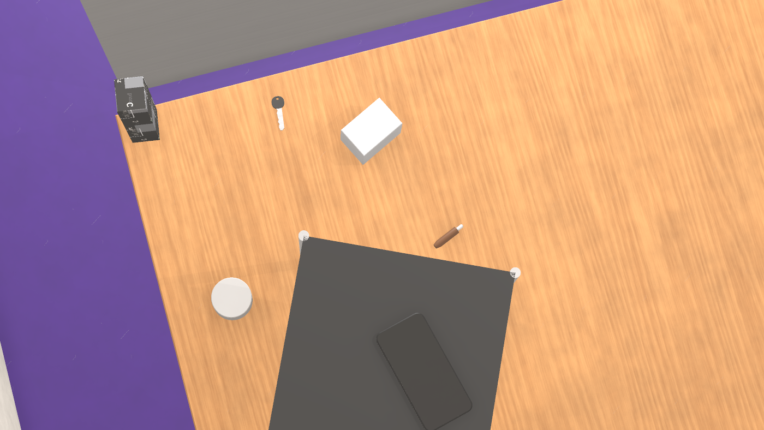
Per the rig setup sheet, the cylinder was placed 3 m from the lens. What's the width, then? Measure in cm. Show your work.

Depth ≈ 300.0 cm (given)
Opposite edges: (211, 299), (252, 299)
Span in the image = 252 - 211 = 41 px
Focal length ≈ 1720 px
Actual span = depth · span in the image / focal length = 300.0 · 41 / 1720 = 7.2 cm
